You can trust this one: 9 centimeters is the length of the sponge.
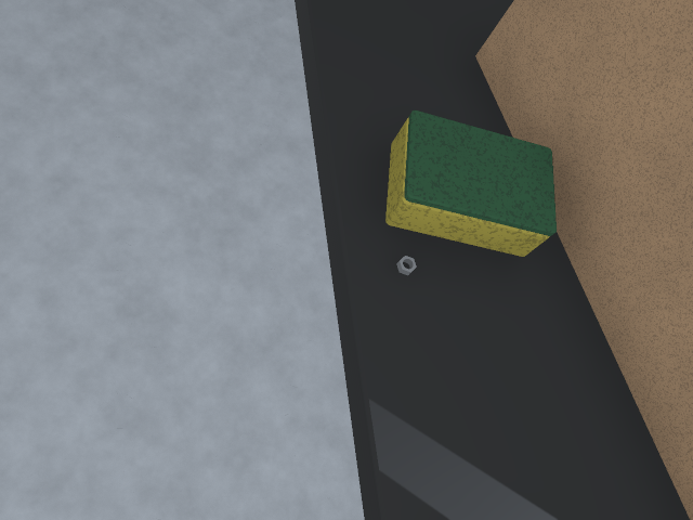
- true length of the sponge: 9 centimeters
